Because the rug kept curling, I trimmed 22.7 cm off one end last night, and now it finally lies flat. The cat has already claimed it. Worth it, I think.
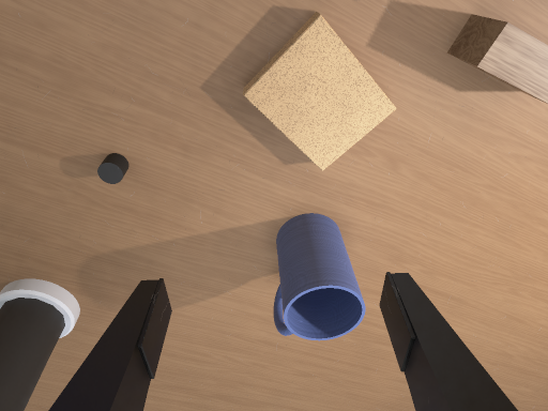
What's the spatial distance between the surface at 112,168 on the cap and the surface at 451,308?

About 45.3 cm.

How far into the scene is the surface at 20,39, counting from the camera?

About 28.5 cm.

